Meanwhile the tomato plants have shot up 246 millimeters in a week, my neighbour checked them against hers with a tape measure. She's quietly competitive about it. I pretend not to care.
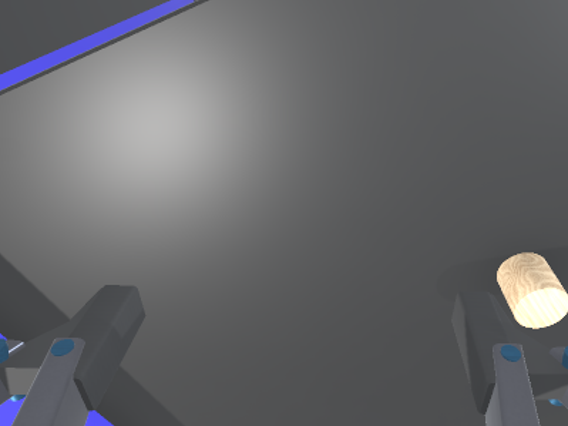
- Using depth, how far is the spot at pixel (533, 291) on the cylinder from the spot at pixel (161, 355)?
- 305 millimeters
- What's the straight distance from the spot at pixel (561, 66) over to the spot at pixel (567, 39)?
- 15 millimeters
